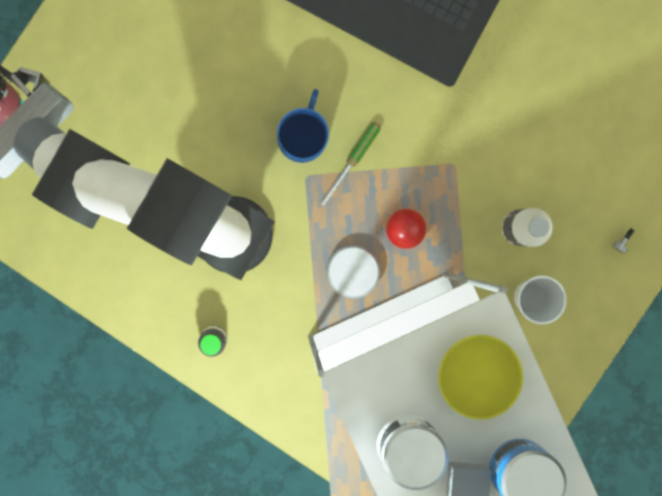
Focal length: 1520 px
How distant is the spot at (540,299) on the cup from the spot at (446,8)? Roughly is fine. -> about 0.5 m
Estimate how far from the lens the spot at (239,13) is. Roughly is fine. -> about 2.5 m
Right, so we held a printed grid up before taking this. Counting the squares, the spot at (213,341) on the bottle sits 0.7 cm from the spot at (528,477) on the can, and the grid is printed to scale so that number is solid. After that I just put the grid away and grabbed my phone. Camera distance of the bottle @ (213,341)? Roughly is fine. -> about 2.3 m
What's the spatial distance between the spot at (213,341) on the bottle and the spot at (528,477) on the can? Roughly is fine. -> Roughly 0.7 m. The 0.7 cm figure must have the wrong number or unit.
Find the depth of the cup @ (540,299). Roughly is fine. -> about 2.5 m
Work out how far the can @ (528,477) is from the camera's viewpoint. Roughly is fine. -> about 1.7 m
